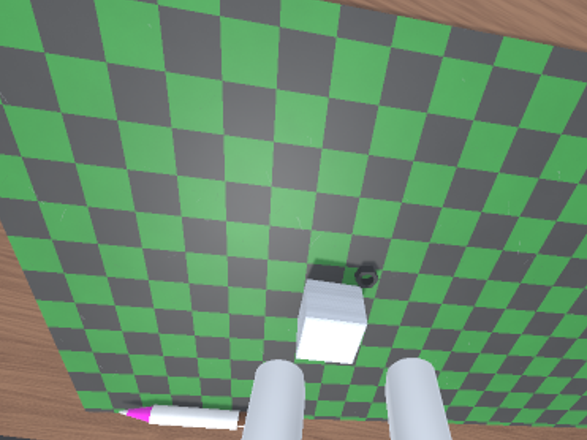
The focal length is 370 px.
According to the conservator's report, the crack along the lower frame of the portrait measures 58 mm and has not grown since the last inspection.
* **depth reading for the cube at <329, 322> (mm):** 253
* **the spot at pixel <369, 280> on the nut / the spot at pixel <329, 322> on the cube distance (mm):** 53
